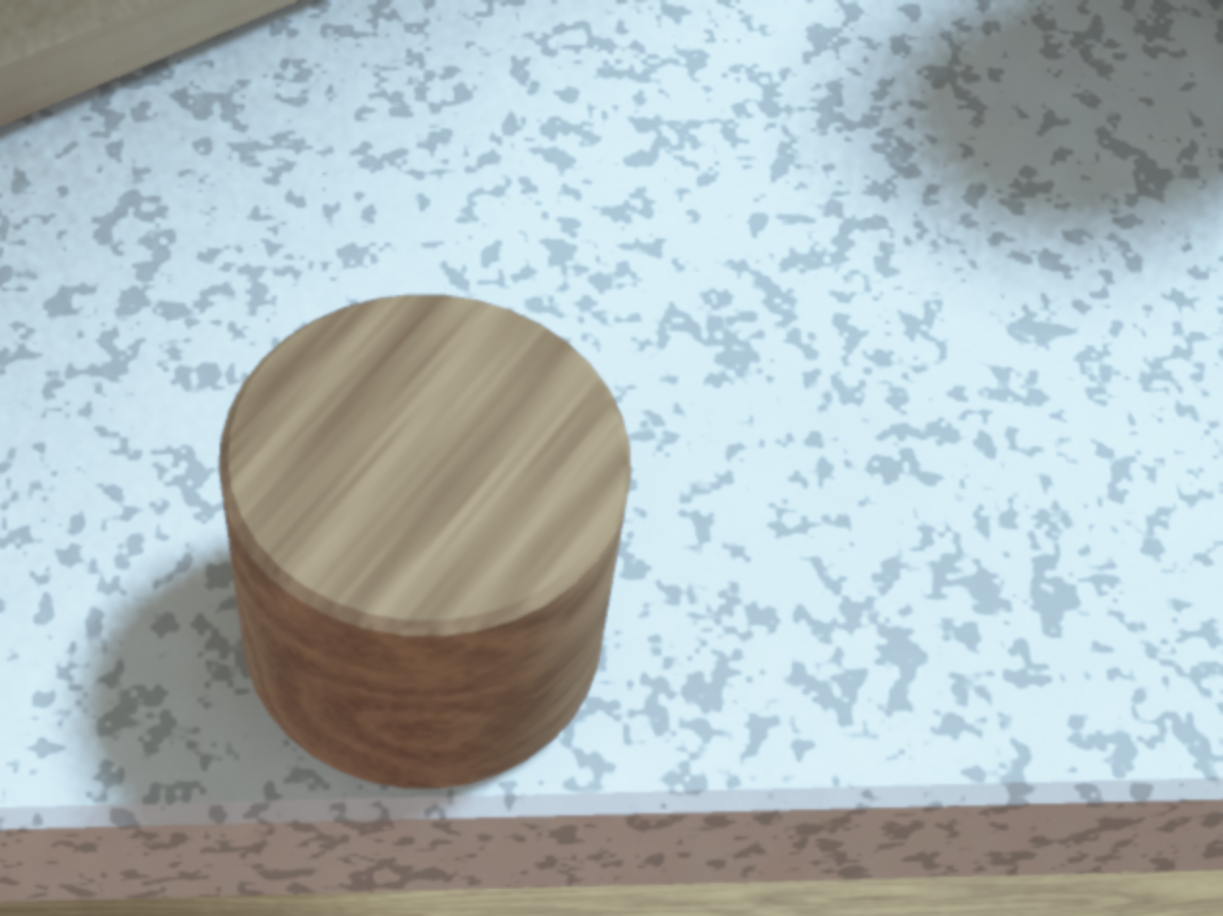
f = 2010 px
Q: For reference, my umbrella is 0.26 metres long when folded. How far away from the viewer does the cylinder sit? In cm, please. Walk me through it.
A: Physical span ≈ 4.3 cm
Opposite edges: (224, 507), (614, 573)
Span in the image = sqrt((614 - 224)^2 + (573 - 507)^2) = 396 px
Distance from the camera = focal length * physical span / span in the image = 2010 * 4.3 / 396 = 21.8 cm
